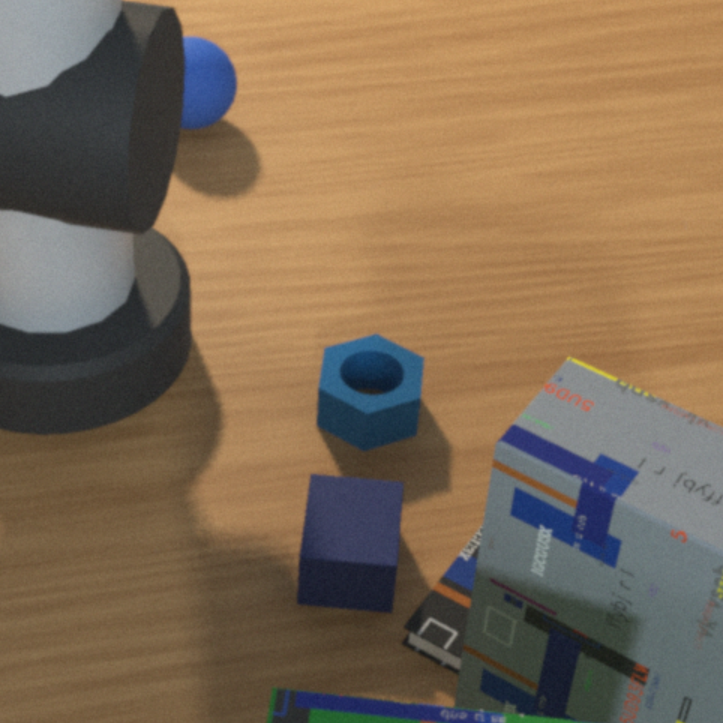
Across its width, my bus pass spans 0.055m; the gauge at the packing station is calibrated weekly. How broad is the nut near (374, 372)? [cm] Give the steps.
Distance ~ 59.4 cm
Opposite edges: (318, 388), (420, 397)
Apparent size = sqrt((420 - 318)**2 + (397 - 388)**2) = 102 px
Focal length ~ 1590 px
Real size = distance * apparent size / focal length = 59.4 * 102 / 1590 = 3.8 cm
